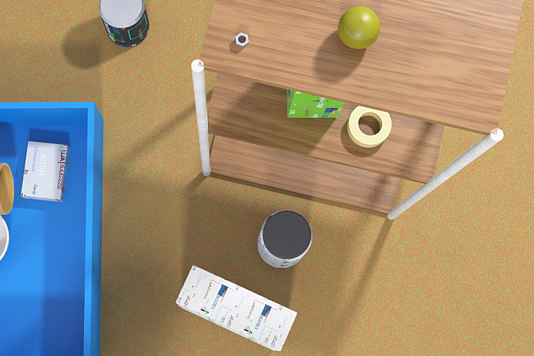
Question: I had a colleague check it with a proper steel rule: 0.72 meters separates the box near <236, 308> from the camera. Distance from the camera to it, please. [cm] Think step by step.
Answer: Distance ≈ 72.0 cm (given)
No estimate is needed, so the answer is 72.0 cm.
